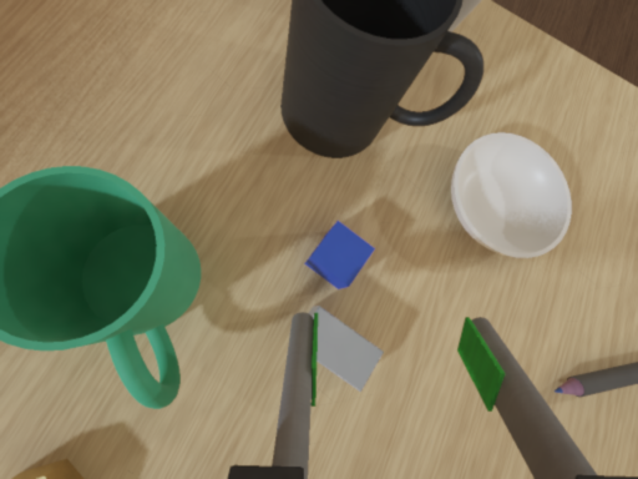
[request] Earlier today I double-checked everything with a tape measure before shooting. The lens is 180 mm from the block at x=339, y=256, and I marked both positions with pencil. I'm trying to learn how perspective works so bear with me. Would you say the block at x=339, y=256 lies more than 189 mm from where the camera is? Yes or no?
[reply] No.
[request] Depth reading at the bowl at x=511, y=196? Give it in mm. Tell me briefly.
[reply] That's 234 mm.
